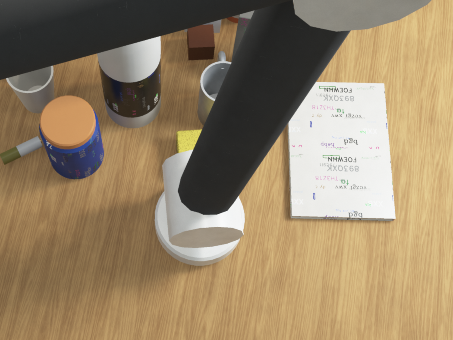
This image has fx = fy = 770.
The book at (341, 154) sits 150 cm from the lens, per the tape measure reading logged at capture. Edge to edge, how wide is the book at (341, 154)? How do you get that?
Distance = 150.0 cm (given)
Opposite edges: (288, 153), (389, 150)
Apparent span = √((389 − 288)² + (153 − 150)²) = 101 px
Physical span = distance × apparent span / focal length = 150.0 × 101 / 770 = 19.7 cm
